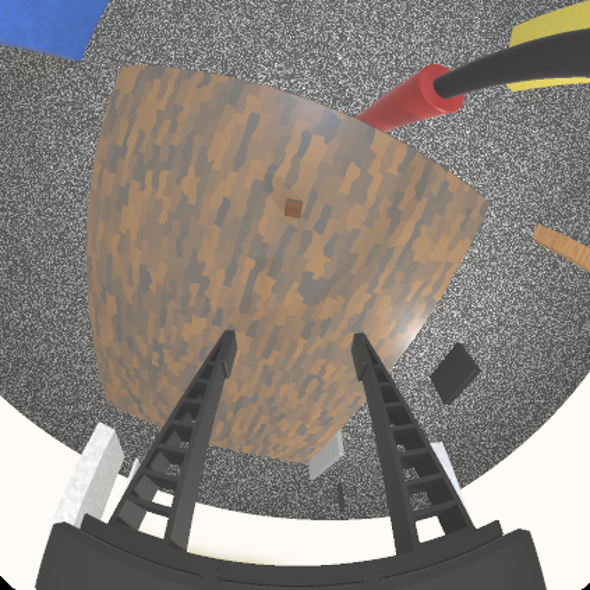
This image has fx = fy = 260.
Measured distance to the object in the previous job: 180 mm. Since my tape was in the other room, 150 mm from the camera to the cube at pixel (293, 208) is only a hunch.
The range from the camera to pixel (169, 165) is 356 mm.
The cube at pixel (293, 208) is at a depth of 372 mm.
